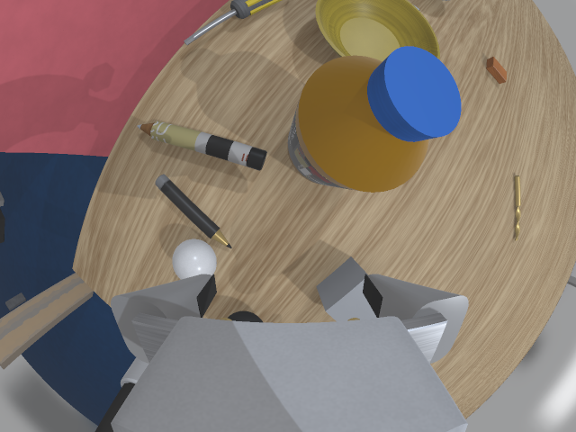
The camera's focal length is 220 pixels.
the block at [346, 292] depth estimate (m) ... 0.168
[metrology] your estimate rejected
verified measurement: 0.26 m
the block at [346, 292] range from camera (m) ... 0.26
